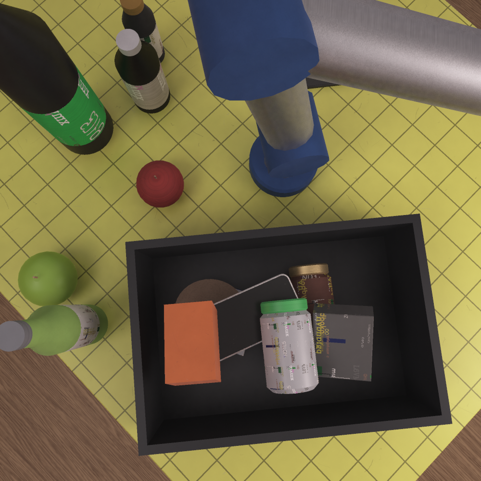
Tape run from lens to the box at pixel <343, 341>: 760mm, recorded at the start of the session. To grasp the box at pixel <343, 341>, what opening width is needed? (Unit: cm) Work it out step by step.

Depth ≈ 76.0 cm (given)
Opposite edges: (314, 341), (372, 343)
Size in pixels = √((372 − 314)² + (343 − 341)²) = 58 px
Focal length ≈ 450 px
Physical size = depth × size in pixels ÷ focal length = 76.0 × 58 ÷ 450 = 9.8 cm
